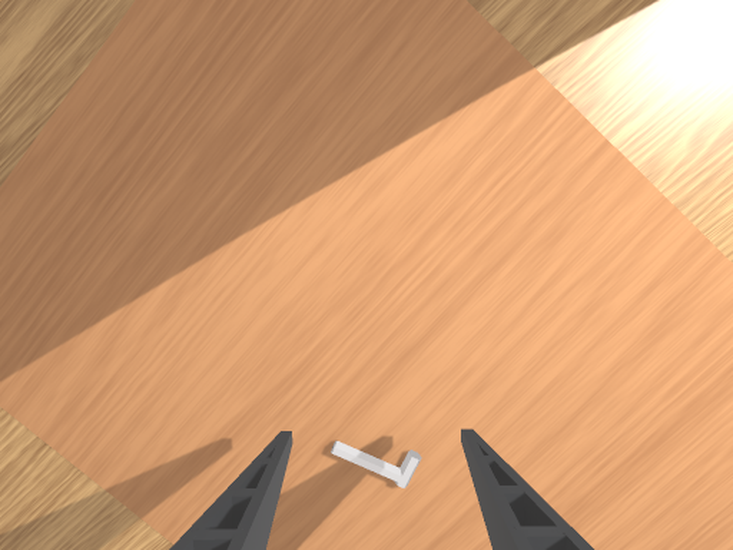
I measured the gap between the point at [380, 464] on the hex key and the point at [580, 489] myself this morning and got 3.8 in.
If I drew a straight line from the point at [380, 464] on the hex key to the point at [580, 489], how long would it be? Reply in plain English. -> The segment joining the point at [380, 464] on the hex key and the point at [580, 489] has a length of 3.8 in.
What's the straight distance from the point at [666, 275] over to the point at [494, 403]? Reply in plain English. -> A straight line from the point at [666, 275] to the point at [494, 403] would be 3.7 in long.
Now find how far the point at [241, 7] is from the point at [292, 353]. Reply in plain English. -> In the real scene, the point at [292, 353] and the point at [241, 7] are separated by 5.9 in, point to point.
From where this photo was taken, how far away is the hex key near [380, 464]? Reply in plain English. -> The hex key near [380, 464] is at a depth of 8.3 in.
